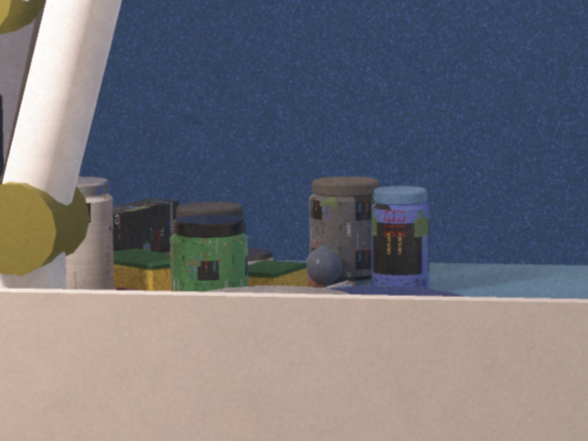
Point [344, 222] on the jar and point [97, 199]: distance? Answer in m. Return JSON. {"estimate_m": 0.33}
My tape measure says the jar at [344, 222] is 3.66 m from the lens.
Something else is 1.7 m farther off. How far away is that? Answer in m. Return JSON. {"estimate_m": 5.36}
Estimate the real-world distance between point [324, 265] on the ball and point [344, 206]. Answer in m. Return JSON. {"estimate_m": 0.08}
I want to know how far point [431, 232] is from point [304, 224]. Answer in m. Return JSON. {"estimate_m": 0.36}
